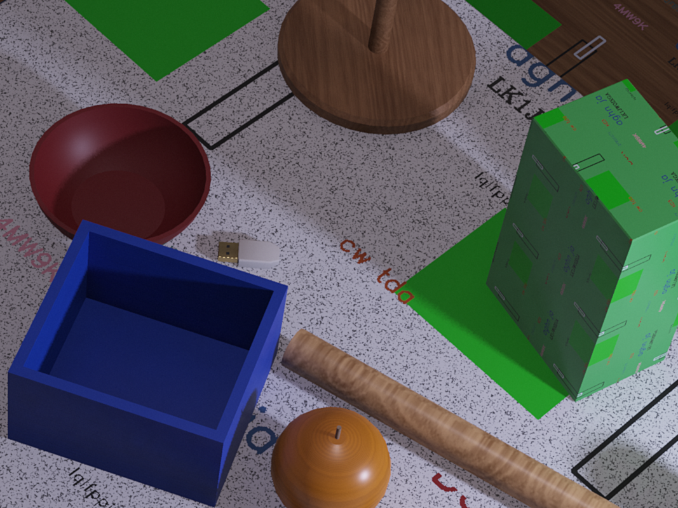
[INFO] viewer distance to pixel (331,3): 1.53 meters
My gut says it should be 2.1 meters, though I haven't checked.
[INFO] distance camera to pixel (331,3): 1.53 meters
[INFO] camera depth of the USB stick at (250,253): 1.41 meters
